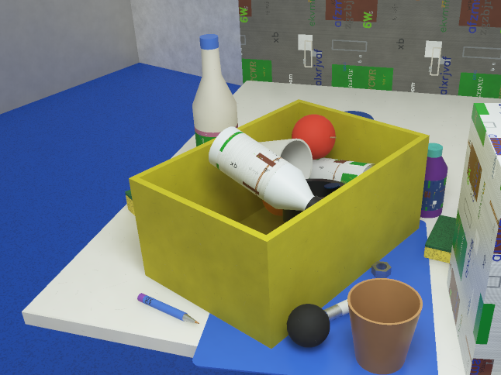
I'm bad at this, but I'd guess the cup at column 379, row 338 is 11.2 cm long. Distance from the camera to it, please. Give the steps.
Real size ≈ 11.7 cm
Endpoints: (381, 278), (394, 371)
Size in pixels = √((394 − 381)² + (371 − 278)²) = 94 px
Focal length ≈ 630 px
Depth = focal length × real size ÷ size in pixels = 630 × 11.7 ÷ 94 = 78.4 cm
